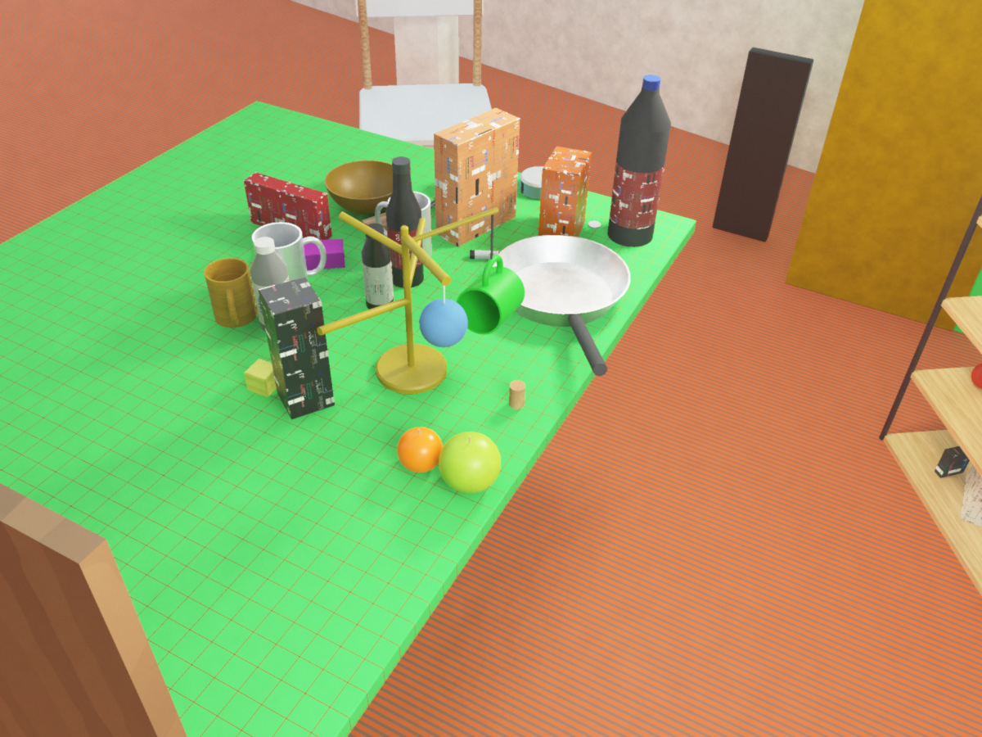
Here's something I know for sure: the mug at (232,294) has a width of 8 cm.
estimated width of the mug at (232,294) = 8 cm.
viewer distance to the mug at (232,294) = 166 cm.
